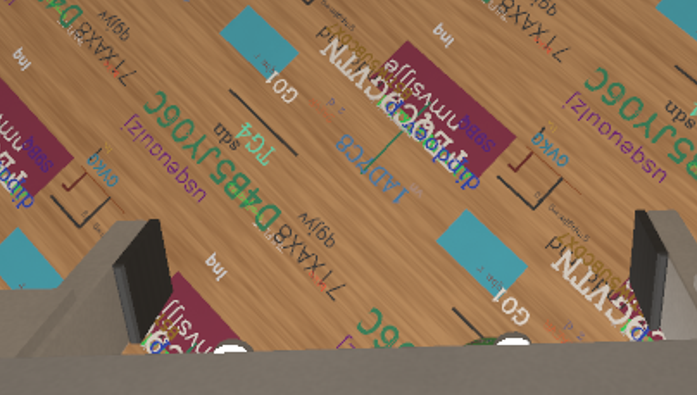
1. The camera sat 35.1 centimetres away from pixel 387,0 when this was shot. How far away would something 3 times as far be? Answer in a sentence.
It works out to 105.3 centimetres.
